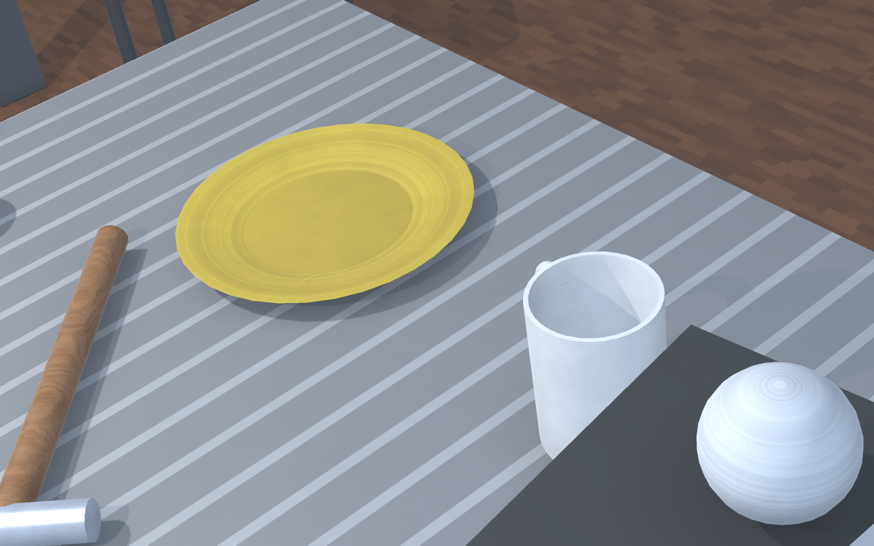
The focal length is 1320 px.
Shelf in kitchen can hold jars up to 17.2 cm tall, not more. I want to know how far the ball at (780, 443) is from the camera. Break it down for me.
Real size ≈ 5.5 cm
Edge pixels: (696, 443), (862, 443)
Apparent size = 862 − 696 = 166 px
Depth = focal length × real size / apparent size = 1320 × 5.5 / 166 = 43.7 cm
